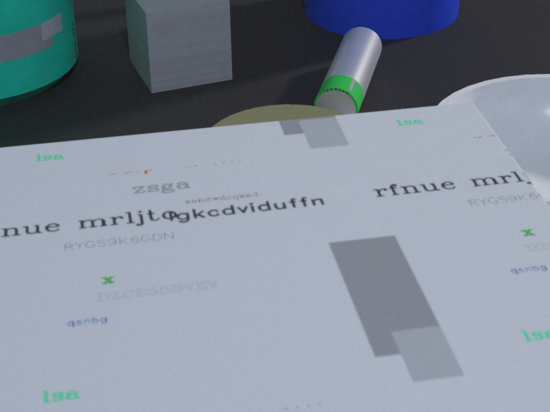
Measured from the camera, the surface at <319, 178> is 34 cm away.
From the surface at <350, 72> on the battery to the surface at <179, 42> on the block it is 8 cm.
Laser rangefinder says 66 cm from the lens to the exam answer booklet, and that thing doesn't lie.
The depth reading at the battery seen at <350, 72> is 50 cm.
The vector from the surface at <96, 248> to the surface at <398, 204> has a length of 8 cm.
